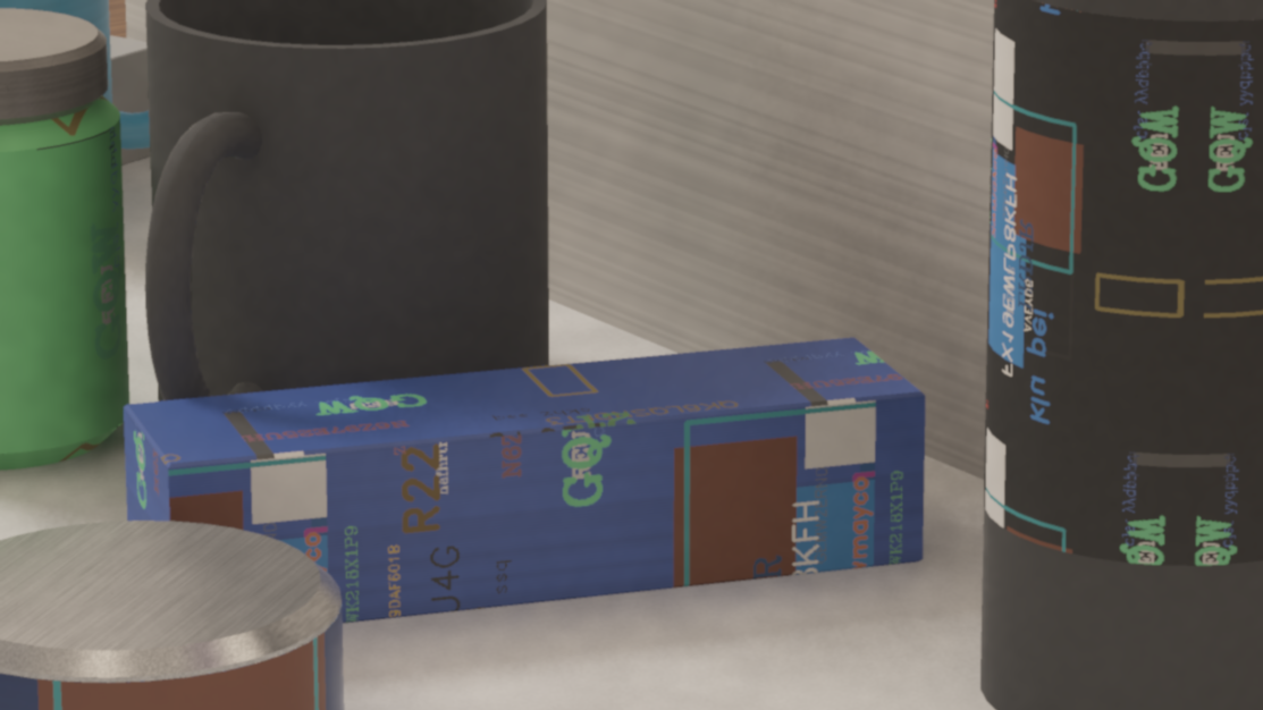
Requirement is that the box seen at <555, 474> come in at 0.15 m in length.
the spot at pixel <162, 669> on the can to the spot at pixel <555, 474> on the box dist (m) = 0.15
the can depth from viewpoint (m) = 0.97
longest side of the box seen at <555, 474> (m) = 0.17
